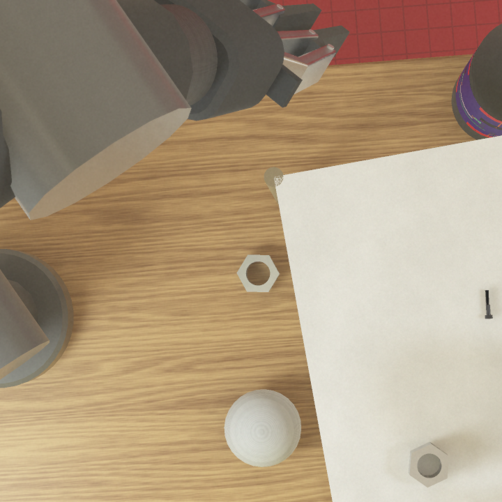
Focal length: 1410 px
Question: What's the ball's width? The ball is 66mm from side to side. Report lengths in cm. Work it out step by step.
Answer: True size = 6.6 cm (your figure)
There's nothing to calculate: the width is 6.6 cm.
